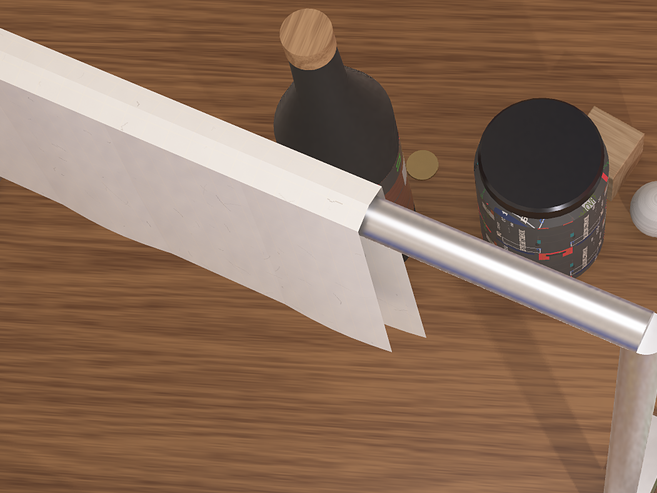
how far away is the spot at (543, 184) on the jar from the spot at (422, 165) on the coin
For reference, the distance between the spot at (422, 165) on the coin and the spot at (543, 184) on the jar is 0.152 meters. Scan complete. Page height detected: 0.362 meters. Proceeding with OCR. 0.152 meters
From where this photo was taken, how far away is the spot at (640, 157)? 0.973 meters
